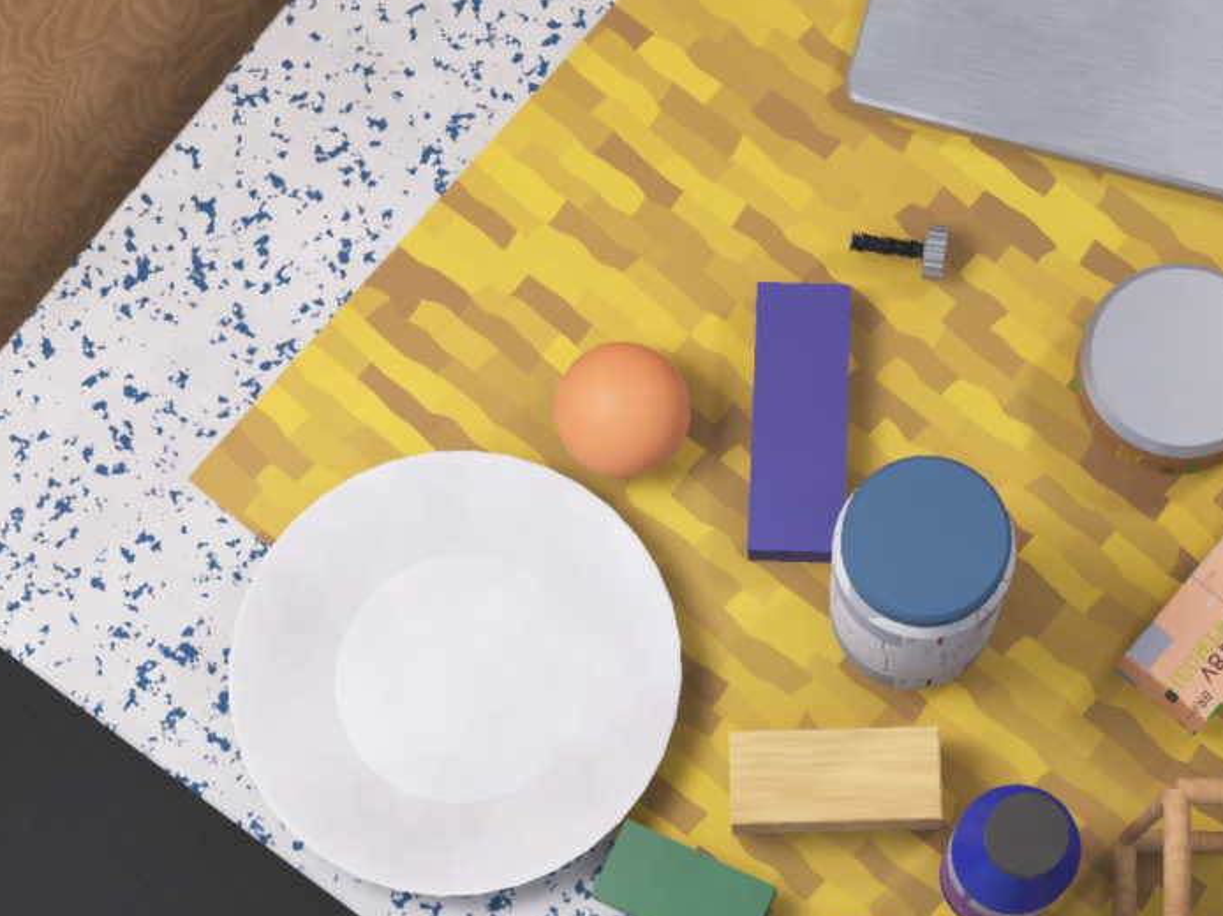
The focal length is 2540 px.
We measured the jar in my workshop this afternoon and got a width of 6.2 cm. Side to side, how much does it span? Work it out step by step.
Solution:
True size = 6.2 cm (as stated)
So the width is 6.2 cm.
